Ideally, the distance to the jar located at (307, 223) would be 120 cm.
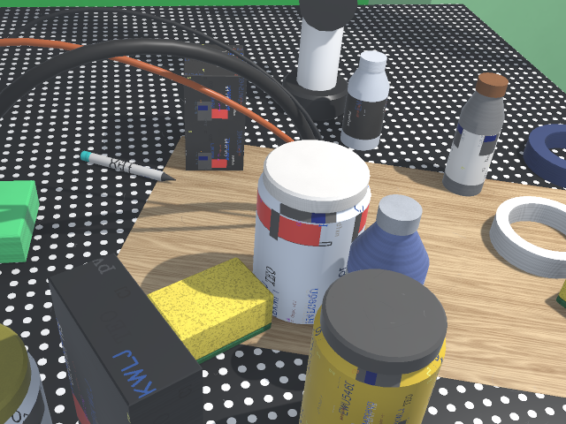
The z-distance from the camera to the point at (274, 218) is 48.6 cm.
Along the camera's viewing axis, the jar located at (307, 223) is 47.3 cm out.
